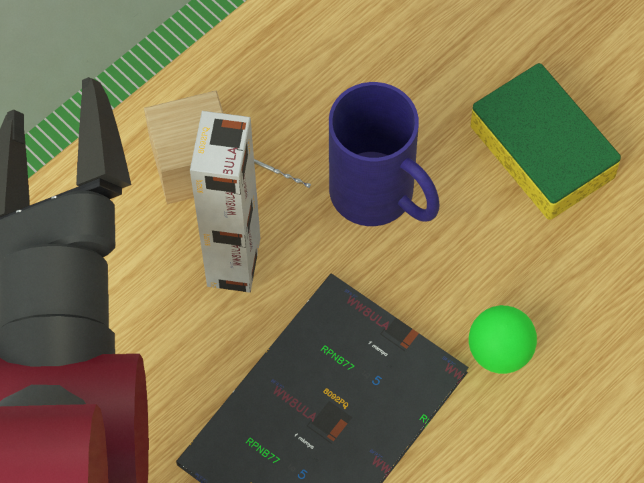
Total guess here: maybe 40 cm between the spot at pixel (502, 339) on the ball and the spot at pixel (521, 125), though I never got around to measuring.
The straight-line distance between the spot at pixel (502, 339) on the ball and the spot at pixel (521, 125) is 19 cm.
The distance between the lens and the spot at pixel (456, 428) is 152 cm.
